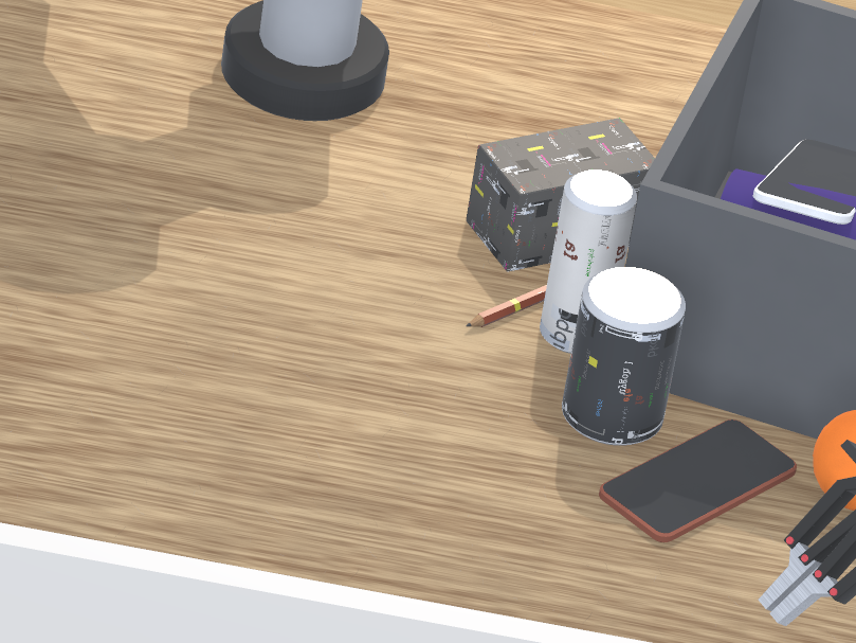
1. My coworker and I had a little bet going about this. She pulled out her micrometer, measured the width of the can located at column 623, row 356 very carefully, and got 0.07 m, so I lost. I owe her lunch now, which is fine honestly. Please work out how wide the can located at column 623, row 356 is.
The stated value is 0.07 m.
